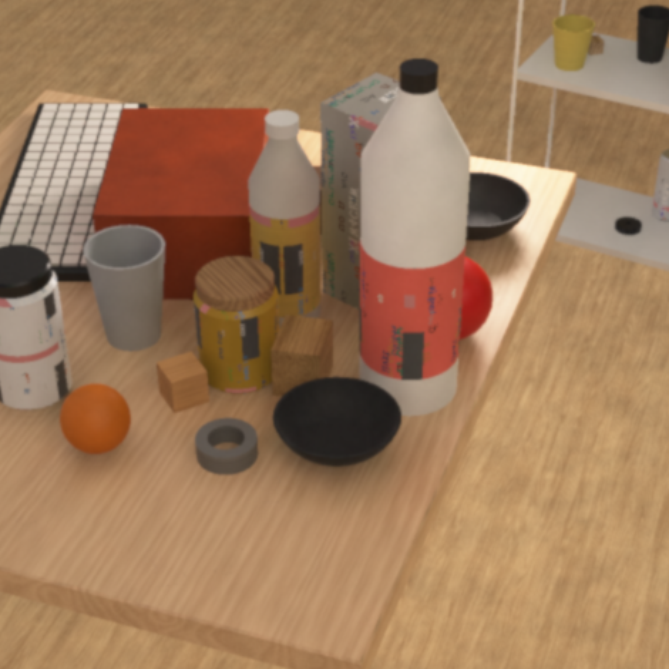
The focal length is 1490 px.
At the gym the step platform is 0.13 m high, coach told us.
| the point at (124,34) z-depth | 3.7 m |
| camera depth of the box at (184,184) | 1.5 m |
